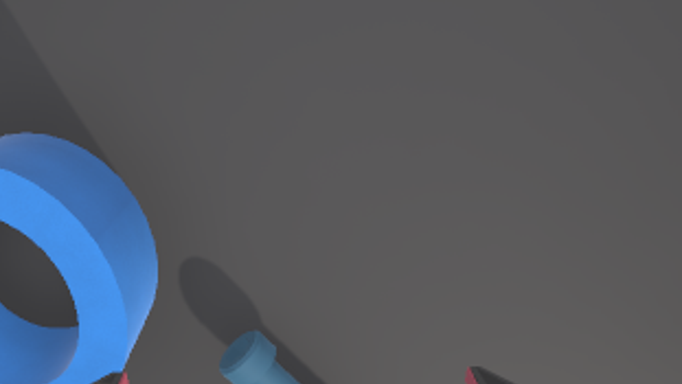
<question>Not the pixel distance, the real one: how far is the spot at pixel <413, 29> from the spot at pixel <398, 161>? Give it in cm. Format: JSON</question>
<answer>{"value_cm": 5.2}</answer>
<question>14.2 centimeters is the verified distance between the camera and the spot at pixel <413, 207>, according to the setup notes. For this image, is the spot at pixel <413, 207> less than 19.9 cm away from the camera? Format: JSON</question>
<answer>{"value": true}</answer>
